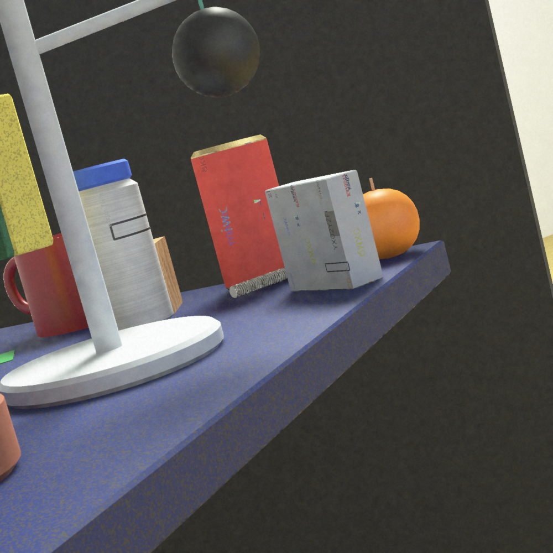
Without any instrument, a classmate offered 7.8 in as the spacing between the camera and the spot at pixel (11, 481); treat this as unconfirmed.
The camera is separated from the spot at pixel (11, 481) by 17 in.
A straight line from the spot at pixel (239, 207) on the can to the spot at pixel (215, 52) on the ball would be 8.5 in long.
